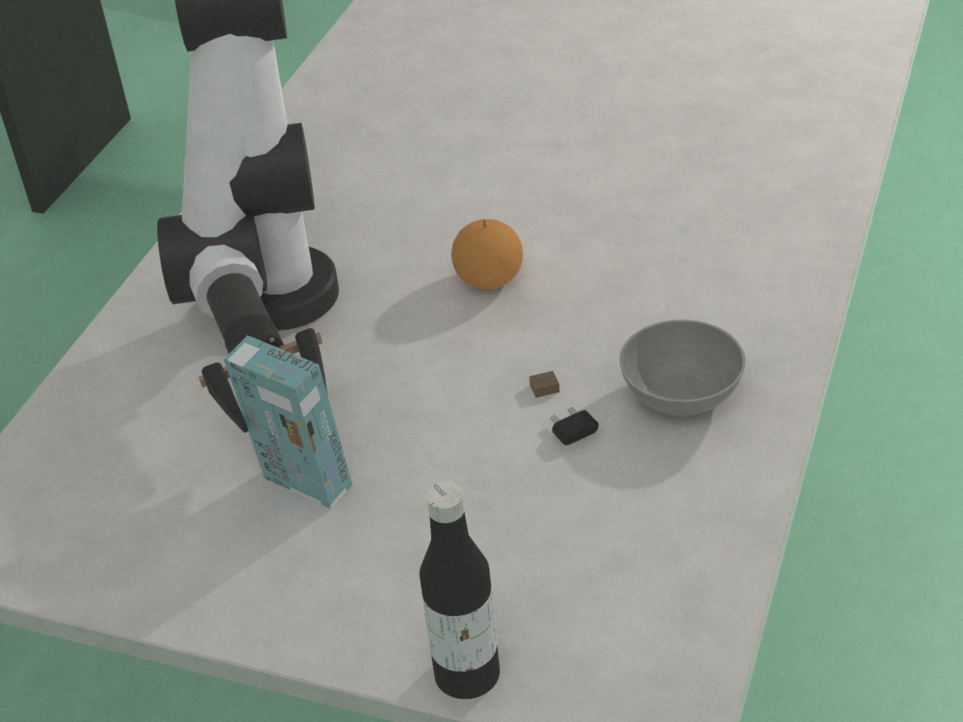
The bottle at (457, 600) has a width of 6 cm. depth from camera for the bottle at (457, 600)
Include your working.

True size ≈ 6.0 cm (from the question)
Opposite edges: (422, 595), (490, 585)
Apparent size = √((490 - 422)² + (595 - 585)²) = 69 px
Focal length ≈ 1540 px
Depth = focal length · true size / apparent size = 1540 · 6.0 / 69 = 133.9 cm
